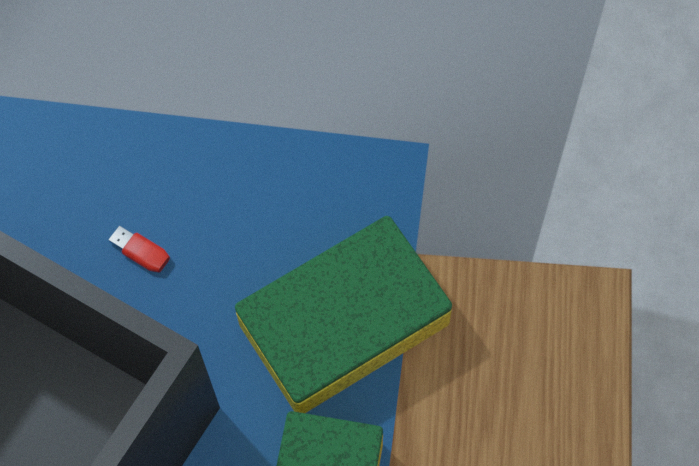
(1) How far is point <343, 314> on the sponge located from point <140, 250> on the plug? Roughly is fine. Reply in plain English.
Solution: Just about 14cm.
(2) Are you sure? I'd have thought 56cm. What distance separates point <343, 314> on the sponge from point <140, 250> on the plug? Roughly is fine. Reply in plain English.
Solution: Roughly 14cm in a straight line.
